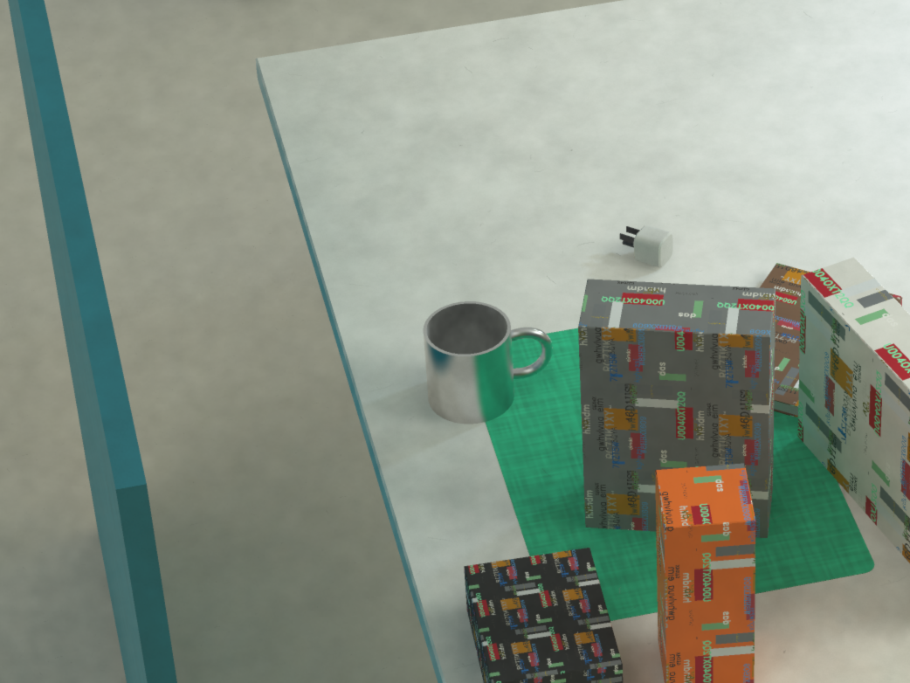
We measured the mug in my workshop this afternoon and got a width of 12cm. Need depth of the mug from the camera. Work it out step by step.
Actual size = 12.0 cm (from the question)
Opposite edges: (426, 365), (551, 356)
Apparent size = √((551 - 426)² + (365 - 356)²) = 125 px
Focal length ≈ 3140 px
Depth = focal length · actual size / apparent size = 3140 · 12.0 / 125 = 301.4 cm
